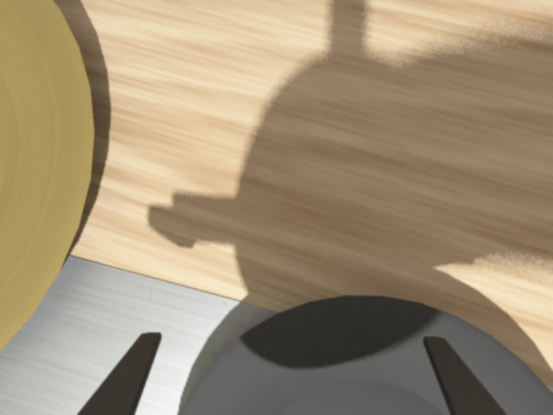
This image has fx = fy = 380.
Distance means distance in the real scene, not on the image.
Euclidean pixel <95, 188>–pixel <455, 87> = 0.18 meters
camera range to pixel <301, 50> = 0.19 meters
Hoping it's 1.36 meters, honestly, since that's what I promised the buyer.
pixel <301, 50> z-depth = 0.19 meters
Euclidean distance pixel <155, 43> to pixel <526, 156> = 0.19 meters
